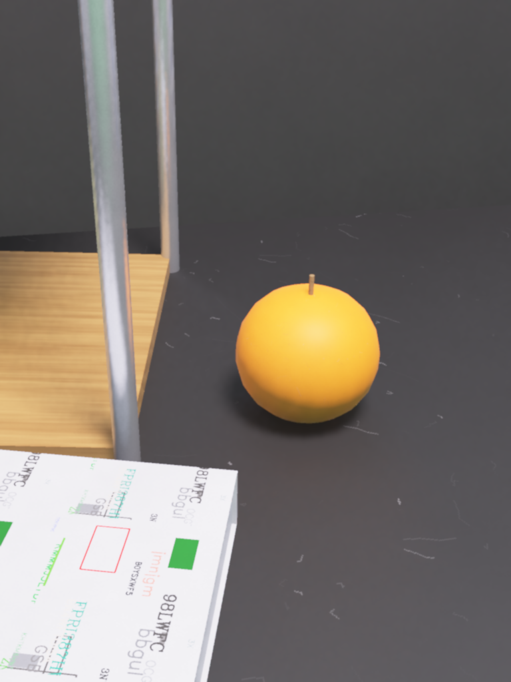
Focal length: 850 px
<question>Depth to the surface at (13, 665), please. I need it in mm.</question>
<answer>273</answer>
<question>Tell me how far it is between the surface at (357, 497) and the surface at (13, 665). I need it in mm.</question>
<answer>175</answer>
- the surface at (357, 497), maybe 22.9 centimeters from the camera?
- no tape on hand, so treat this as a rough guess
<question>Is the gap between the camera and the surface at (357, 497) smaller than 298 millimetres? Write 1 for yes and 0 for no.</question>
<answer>0</answer>
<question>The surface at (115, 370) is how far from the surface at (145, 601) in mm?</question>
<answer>111</answer>
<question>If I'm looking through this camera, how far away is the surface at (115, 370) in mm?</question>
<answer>373</answer>
